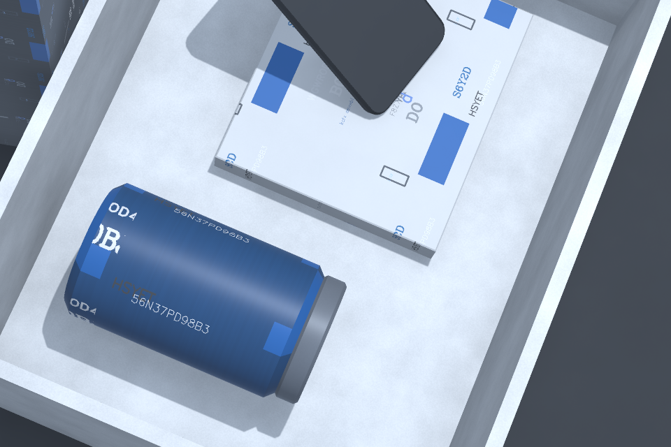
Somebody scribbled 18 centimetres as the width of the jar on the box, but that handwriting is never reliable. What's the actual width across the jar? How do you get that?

Depth ≈ 102.6 cm
Opposite edges: (174, 359), (230, 227)
Span in pixels = √((230 − 174)² + (359 − 227)²) = 143 px
Focal length ≈ 1730 px
True span = depth × span in pixels ÷ focal length = 102.6 × 143 ÷ 1730 = 8.5 cm
